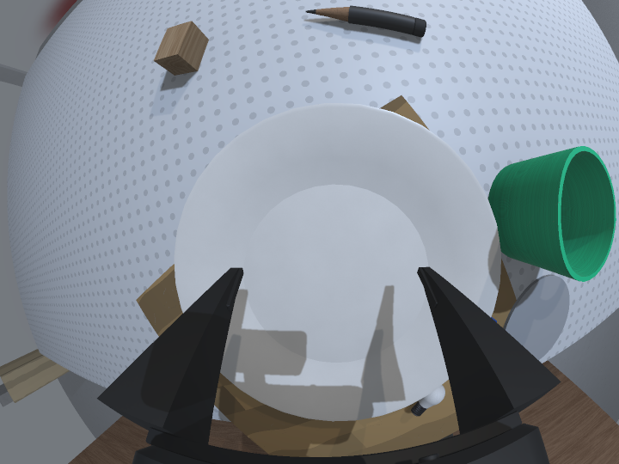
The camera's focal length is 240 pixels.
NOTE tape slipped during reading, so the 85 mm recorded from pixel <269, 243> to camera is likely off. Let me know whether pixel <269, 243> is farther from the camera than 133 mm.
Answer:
yes
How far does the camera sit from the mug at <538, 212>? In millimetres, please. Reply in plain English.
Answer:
Somewhere near 91 mm.
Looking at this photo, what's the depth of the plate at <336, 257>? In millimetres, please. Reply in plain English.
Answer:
165 mm from the camera.
